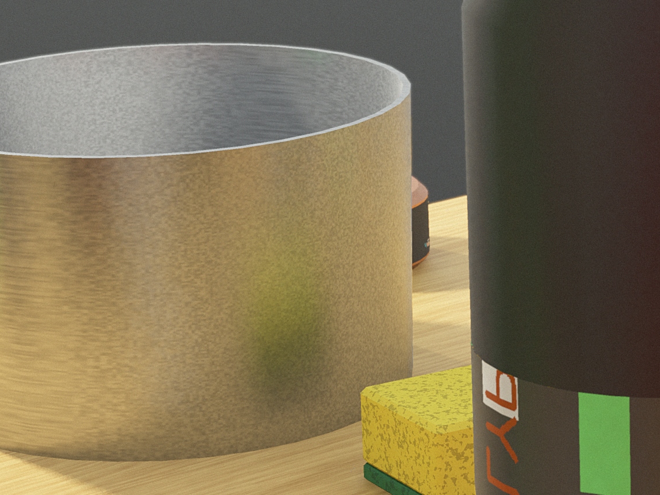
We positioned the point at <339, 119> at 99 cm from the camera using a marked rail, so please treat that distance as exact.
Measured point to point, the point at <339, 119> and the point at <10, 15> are 361.7 cm apart.
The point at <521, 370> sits 52.4 cm from the camera.
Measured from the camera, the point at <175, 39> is 430.8 cm away.
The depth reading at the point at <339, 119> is 99 cm.
